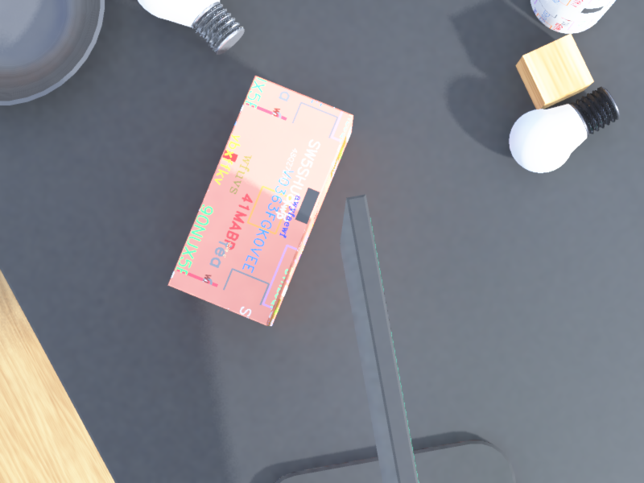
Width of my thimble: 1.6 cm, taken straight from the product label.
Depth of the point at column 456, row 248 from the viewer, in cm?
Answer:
95.3 cm
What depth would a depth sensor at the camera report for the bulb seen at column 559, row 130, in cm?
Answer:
91.8 cm
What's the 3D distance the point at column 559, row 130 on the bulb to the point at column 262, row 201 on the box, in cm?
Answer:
20.3 cm
